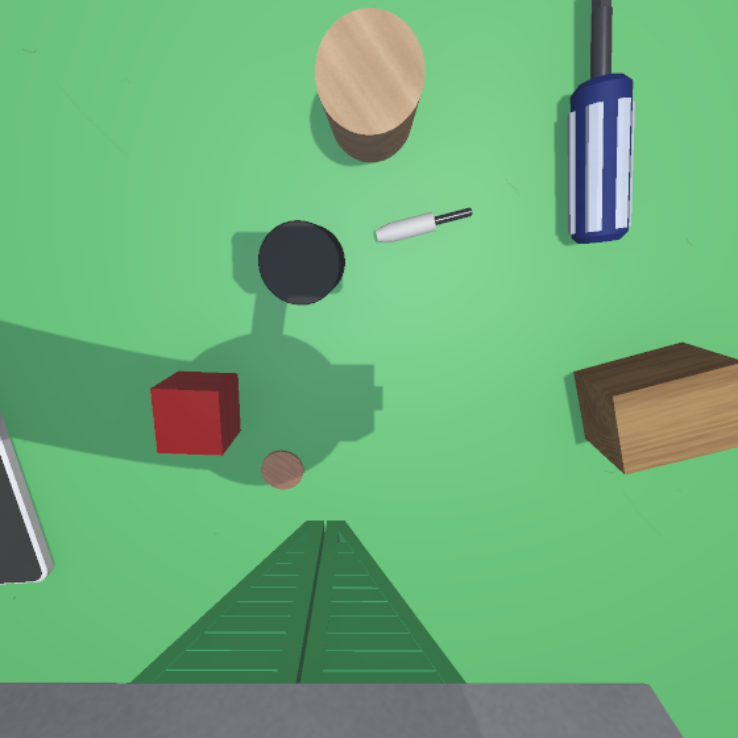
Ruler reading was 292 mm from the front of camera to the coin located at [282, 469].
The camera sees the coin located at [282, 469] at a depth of 292 mm.
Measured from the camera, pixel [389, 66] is 174 mm away.
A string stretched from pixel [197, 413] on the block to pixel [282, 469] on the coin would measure 75 mm.
